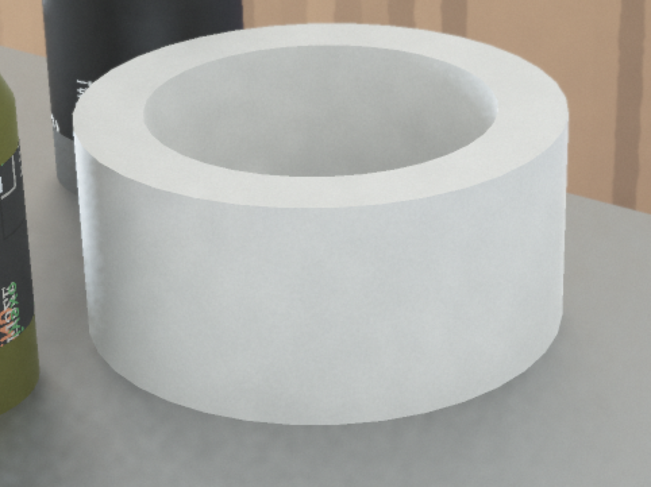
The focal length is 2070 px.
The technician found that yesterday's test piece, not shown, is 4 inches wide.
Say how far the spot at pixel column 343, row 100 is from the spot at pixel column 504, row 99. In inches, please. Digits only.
2

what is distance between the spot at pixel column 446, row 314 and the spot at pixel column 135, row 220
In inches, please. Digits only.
2.5

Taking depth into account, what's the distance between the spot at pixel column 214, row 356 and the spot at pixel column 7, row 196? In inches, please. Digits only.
2

